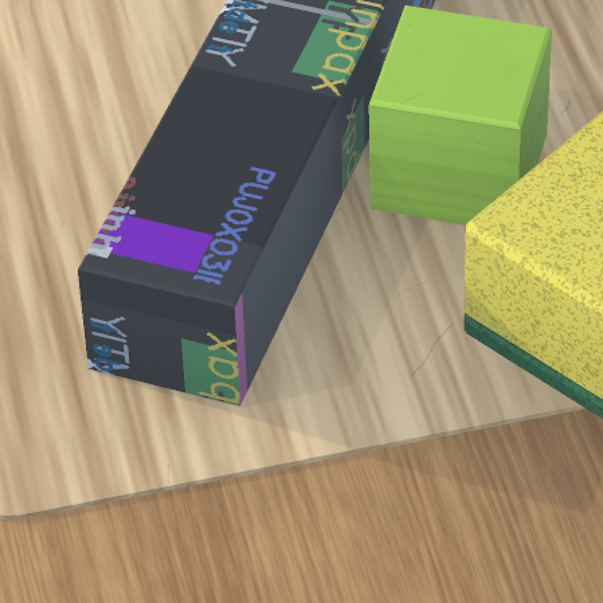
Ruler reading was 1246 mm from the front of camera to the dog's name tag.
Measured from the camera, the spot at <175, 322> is 757 mm away.
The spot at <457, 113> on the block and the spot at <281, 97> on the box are 46 mm apart.
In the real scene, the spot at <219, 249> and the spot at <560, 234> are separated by 84 mm, point to point.
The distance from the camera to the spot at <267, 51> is 808 mm.
